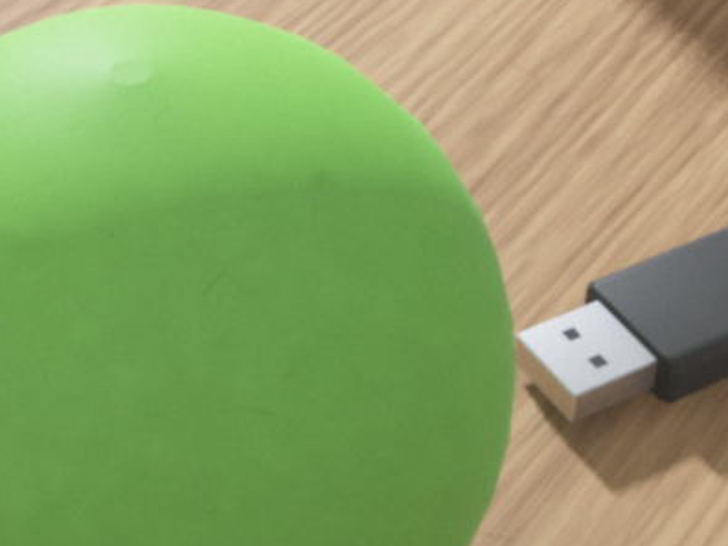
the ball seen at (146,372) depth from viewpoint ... 0.14 m.
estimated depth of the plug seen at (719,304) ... 0.22 m.
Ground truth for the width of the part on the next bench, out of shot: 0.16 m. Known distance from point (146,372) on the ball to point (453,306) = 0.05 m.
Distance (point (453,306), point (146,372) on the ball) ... 0.05 m.
